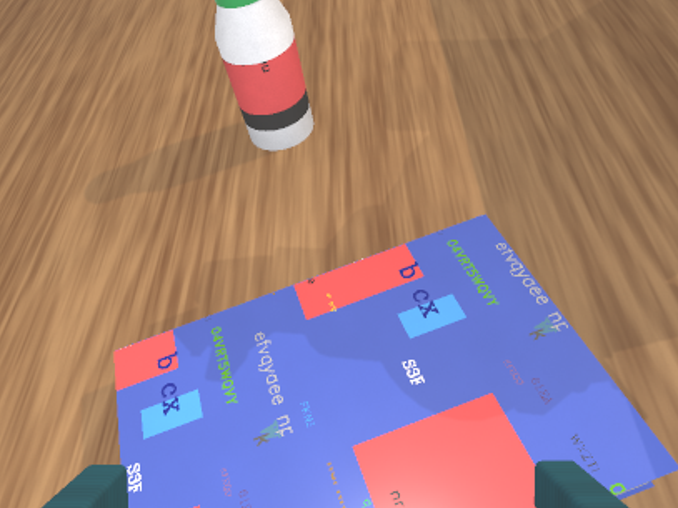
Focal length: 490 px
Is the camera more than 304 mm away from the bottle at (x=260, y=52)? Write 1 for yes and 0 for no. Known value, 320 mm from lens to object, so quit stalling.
1
